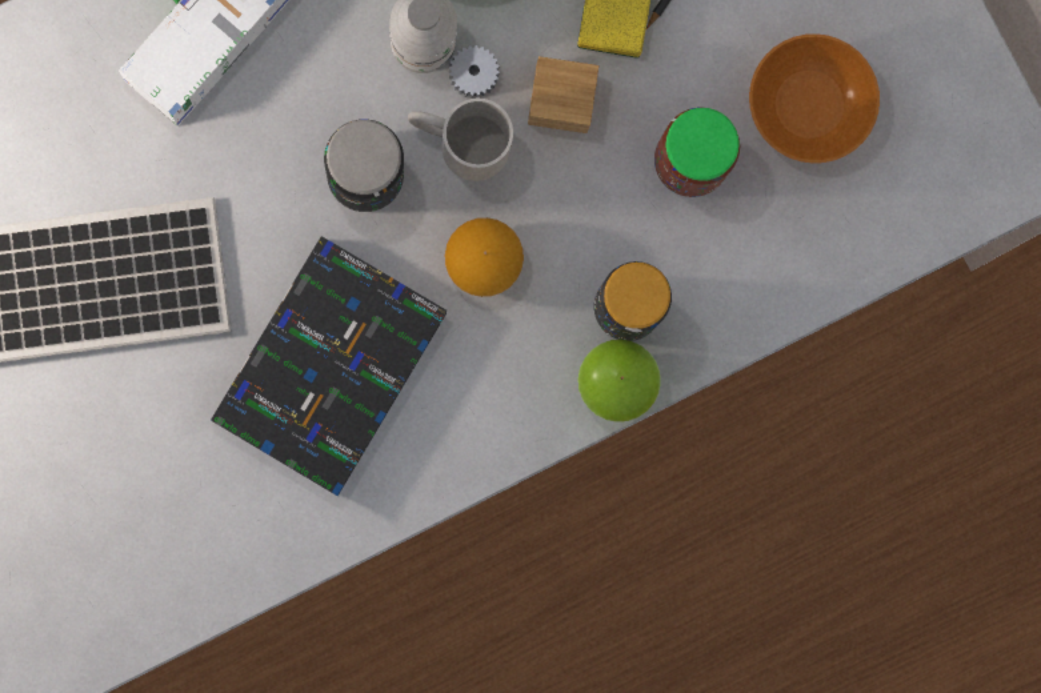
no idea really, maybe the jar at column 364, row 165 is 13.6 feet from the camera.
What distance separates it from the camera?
Approx. 9.9 feet
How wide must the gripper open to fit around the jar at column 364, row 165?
Approx. 0.2 feet
